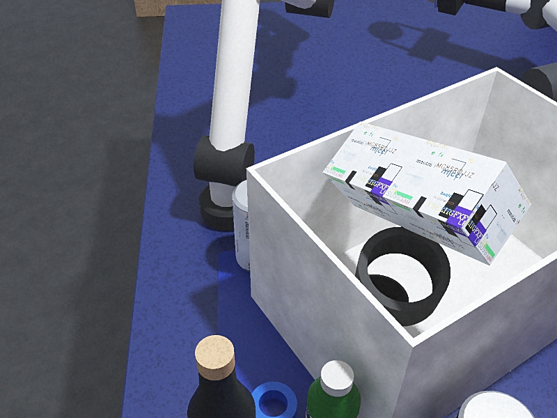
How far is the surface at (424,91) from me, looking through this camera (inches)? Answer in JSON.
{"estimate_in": 44.9}
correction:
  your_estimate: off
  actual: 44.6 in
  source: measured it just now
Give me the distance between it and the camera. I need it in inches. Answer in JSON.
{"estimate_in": 44.6}
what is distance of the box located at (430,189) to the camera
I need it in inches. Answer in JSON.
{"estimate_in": 21.9}
